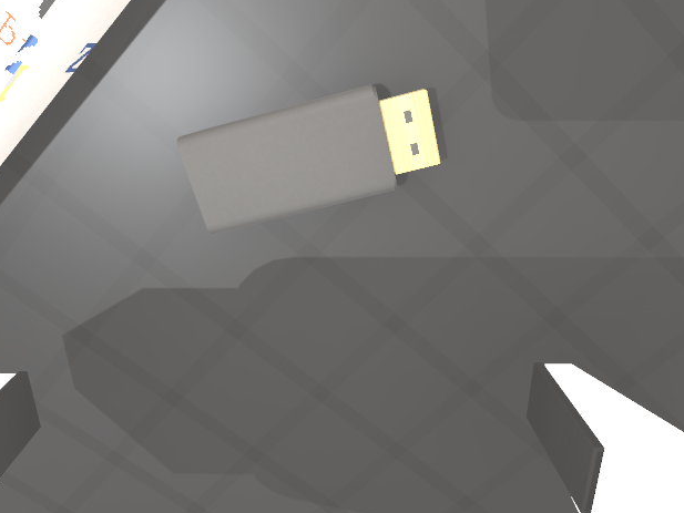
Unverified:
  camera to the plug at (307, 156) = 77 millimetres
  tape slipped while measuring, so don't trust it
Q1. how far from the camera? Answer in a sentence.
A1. The plug at (307, 156) has a depth from the camera of 98 millimetres.

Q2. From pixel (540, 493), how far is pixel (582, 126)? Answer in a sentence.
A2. The Euclidean distance from pixel (540, 493) to pixel (582, 126) measures 94 millimetres.

